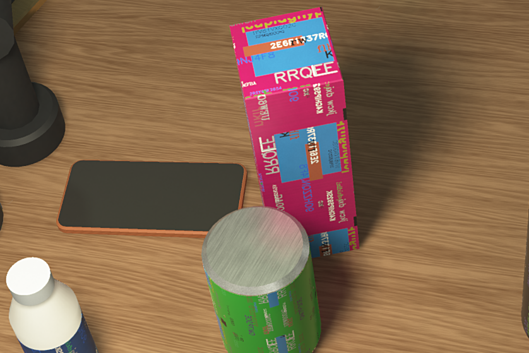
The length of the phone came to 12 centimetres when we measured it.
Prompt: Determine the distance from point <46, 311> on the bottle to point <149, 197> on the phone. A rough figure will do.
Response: 16 centimetres.

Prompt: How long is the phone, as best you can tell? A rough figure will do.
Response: 12 centimetres.

